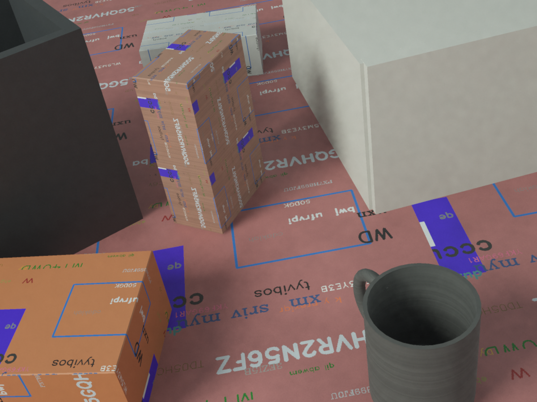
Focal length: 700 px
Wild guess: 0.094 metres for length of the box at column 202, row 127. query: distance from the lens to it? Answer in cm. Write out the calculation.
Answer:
Actual size ≈ 19.8 cm
Edge pixels: (182, 34), (217, 232)
Apparent size = √((217 − 182)² + (232 − 34)²) = 201 px
Depth = focal length × actual size ÷ apparent size = 700 × 19.8 ÷ 201 = 69.0 cm
